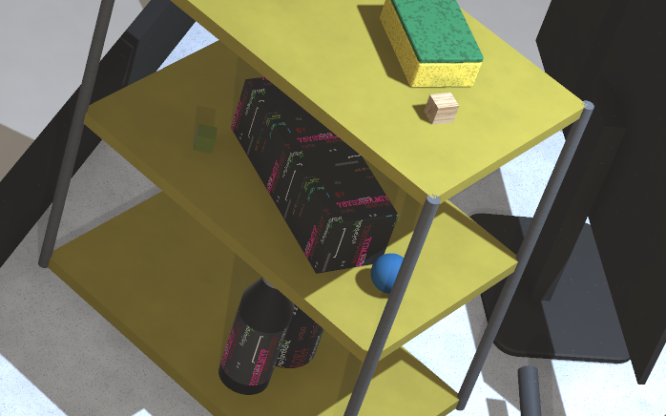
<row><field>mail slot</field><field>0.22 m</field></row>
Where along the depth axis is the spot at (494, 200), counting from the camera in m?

2.99 metres

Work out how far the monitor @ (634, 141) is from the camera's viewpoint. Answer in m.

2.68 metres

